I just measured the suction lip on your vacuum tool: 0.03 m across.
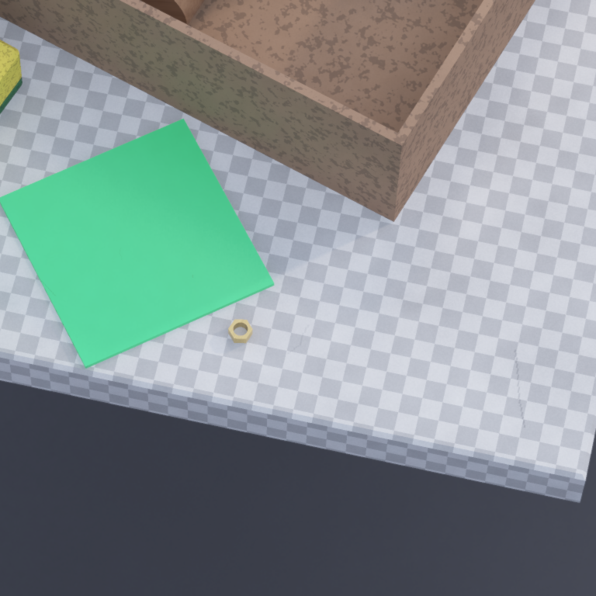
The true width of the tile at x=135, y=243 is 0.1 m.
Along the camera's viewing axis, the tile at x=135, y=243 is 1.58 m out.
